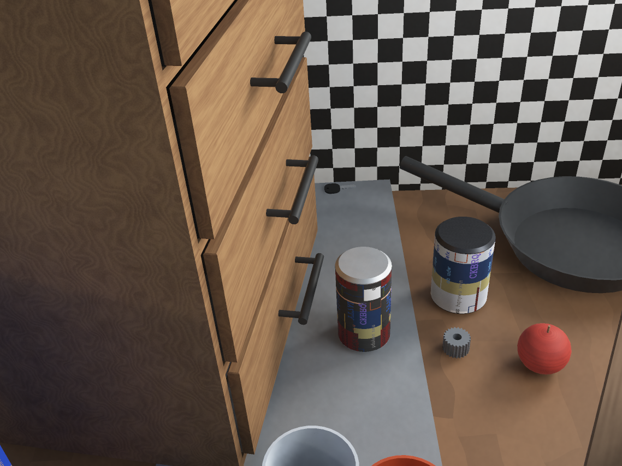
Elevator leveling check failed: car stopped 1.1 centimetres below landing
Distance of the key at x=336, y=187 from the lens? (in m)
Approximately 1.109 m.
